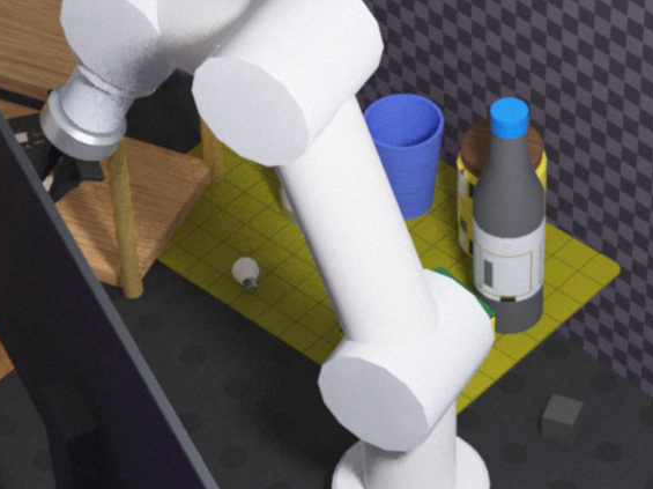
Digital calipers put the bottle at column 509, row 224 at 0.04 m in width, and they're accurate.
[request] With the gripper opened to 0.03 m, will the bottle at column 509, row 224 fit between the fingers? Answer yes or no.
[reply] no
